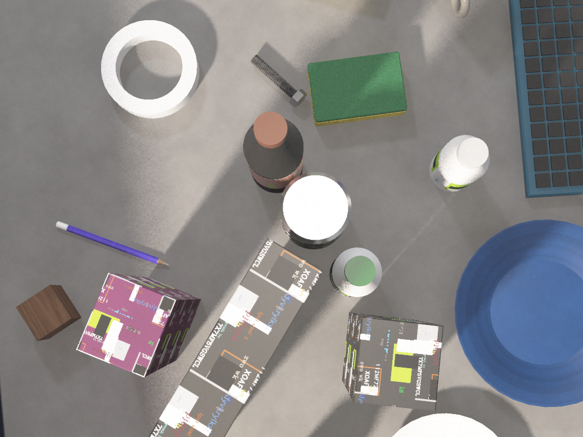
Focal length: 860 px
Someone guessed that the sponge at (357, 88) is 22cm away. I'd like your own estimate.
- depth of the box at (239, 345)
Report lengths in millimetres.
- 669 millimeters.
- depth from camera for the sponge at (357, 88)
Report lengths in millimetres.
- 968 millimeters.
